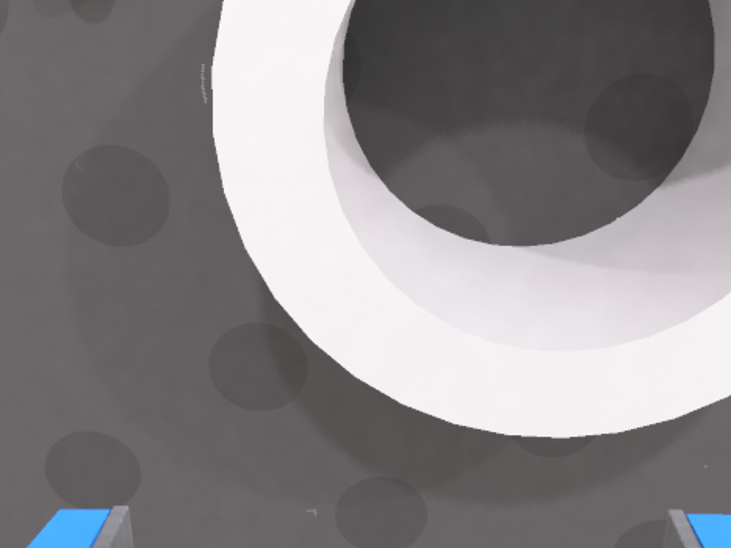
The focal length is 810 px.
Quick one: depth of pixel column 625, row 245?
16.2 cm
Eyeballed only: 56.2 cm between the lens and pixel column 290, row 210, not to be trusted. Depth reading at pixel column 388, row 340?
13.3 cm
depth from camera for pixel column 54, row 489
20.5 cm
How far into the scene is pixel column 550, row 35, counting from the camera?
15.9 cm
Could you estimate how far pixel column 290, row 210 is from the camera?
12.5 cm
